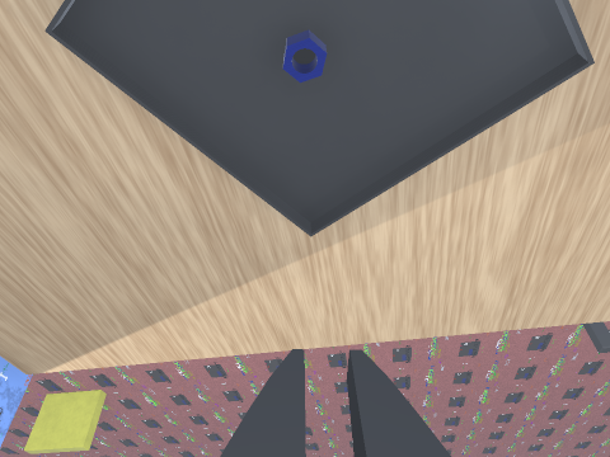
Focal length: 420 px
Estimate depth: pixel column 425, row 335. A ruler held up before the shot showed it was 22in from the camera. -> 22in
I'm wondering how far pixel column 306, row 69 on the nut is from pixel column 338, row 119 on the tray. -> around 2in
